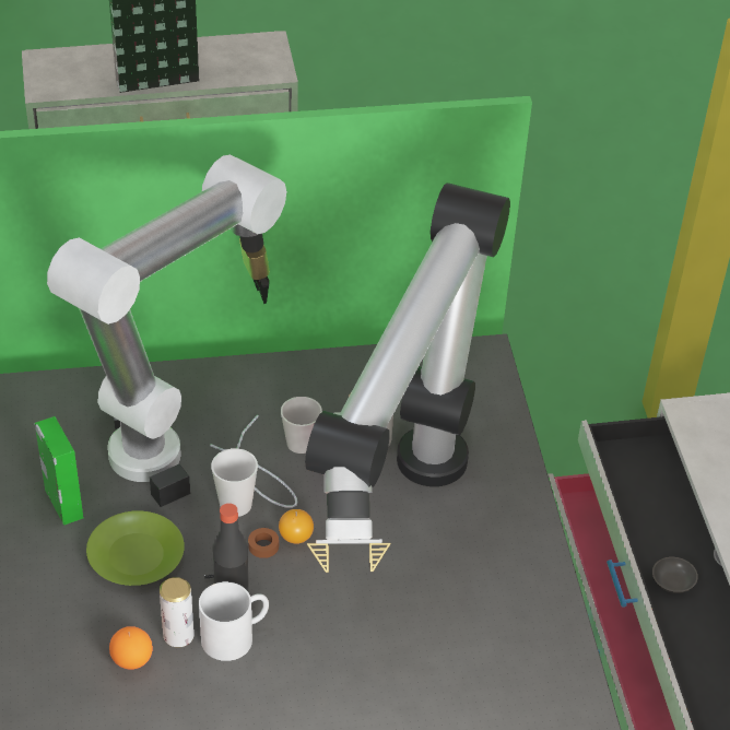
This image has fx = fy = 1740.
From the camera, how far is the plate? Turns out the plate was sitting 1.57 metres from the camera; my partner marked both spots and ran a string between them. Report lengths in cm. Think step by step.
Distance from the camera ~ 157.0 cm (as stated)
No estimate is needed, so the answer is 157.0 cm.
